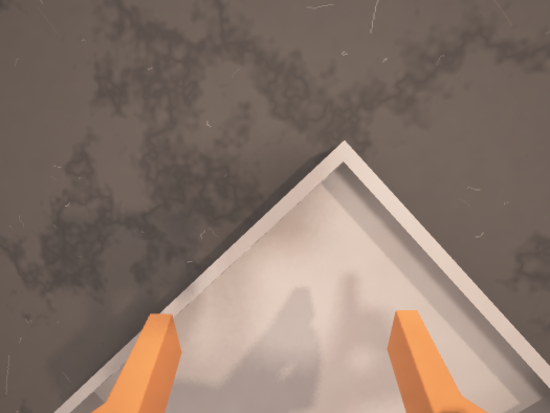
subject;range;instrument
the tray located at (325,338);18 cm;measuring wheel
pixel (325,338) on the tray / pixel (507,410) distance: 9 cm
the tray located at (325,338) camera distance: 18 cm
